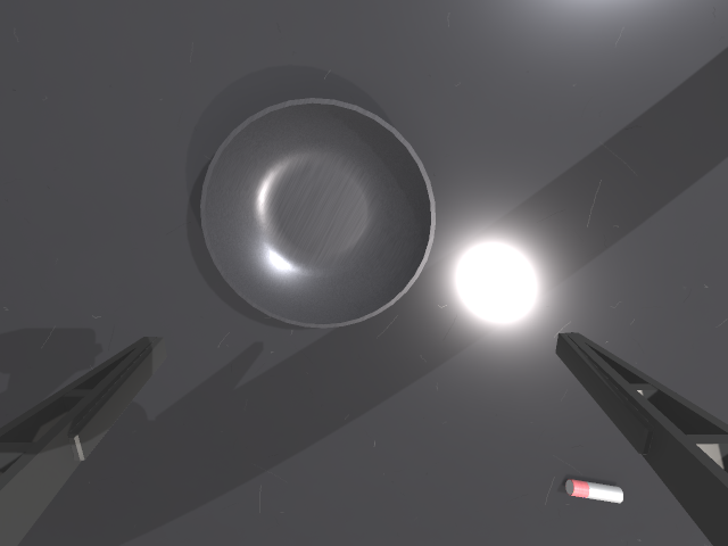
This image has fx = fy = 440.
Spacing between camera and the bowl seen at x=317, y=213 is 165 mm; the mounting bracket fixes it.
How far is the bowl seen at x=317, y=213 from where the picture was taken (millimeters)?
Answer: 165 mm
